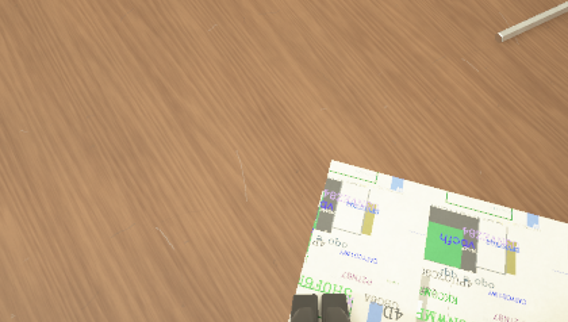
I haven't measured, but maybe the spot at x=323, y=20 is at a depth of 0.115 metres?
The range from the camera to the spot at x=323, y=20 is 0.272 metres.
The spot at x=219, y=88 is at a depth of 0.246 metres.
